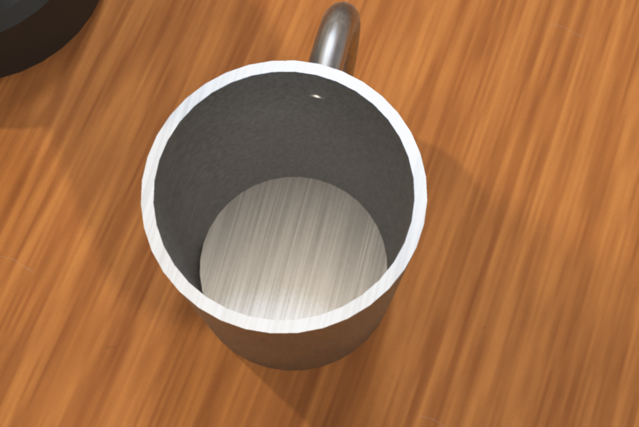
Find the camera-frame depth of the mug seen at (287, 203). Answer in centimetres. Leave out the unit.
28.8
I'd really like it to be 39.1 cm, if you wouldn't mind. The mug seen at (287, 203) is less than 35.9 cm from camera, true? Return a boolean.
True
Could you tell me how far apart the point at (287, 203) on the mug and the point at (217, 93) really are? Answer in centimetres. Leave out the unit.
8.3
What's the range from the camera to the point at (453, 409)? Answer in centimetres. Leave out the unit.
27.2
